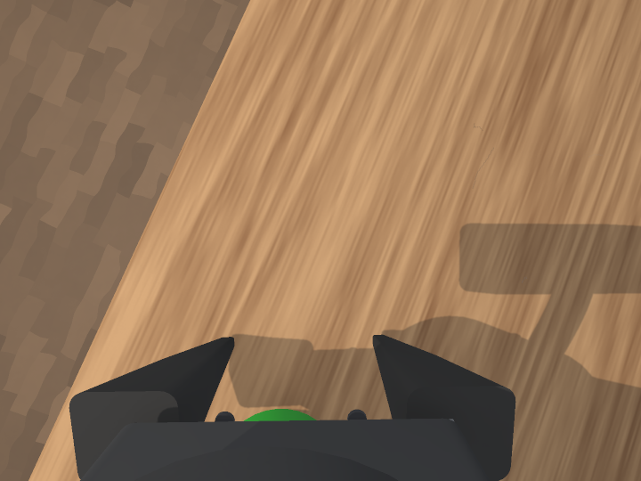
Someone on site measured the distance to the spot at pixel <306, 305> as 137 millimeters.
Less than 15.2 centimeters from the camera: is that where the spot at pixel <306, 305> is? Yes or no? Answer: Yes.
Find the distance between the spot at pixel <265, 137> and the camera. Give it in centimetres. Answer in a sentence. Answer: The scene depth at the spot at pixel <265, 137> is 14 centimeters.
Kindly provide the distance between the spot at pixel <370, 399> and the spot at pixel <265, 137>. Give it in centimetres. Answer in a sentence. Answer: Measured point to point, the spot at pixel <370, 399> and the spot at pixel <265, 137> are 11 centimeters apart.
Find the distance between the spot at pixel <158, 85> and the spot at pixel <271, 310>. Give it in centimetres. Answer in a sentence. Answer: In the real scene, the spot at pixel <158, 85> and the spot at pixel <271, 310> are separated by 66.4 centimeters, point to point.
